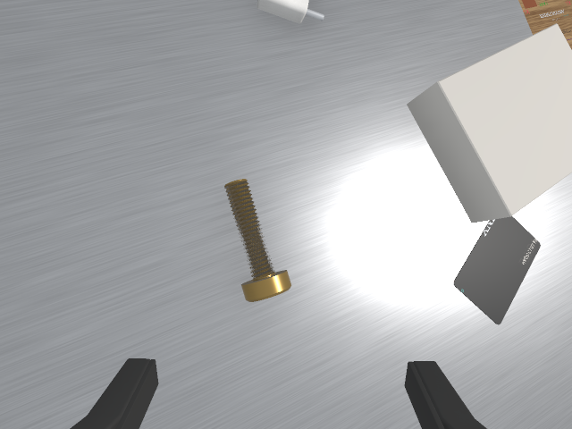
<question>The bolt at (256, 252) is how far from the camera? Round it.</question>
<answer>22 centimetres</answer>
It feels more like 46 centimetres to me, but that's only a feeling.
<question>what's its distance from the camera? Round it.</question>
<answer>22 centimetres</answer>
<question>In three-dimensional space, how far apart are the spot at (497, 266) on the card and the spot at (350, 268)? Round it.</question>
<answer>13 centimetres</answer>
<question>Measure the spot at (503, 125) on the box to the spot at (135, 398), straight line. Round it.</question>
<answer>29 centimetres</answer>
